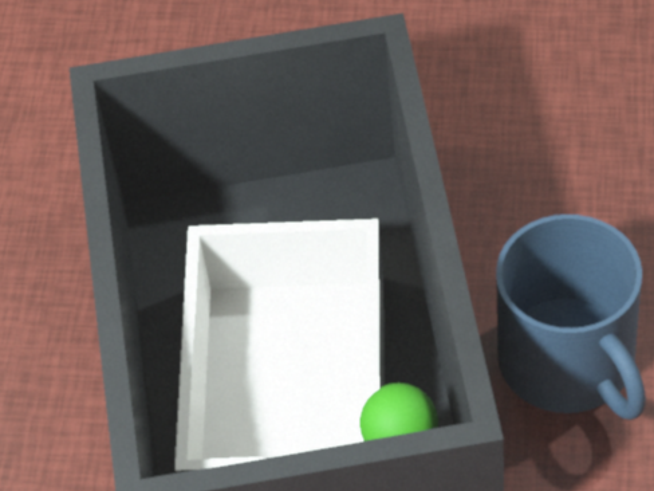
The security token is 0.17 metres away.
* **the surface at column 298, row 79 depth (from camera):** 1.26 metres
